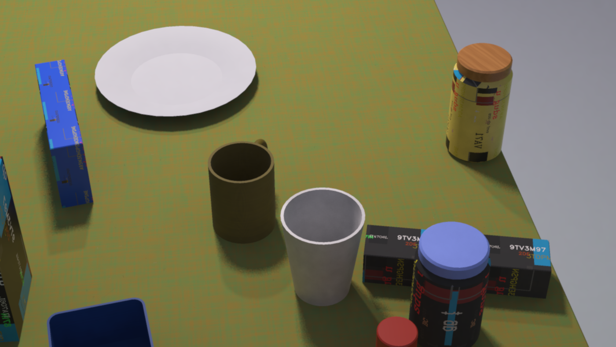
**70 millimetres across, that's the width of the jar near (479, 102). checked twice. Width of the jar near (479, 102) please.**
70 millimetres

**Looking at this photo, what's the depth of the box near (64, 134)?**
~1189 millimetres

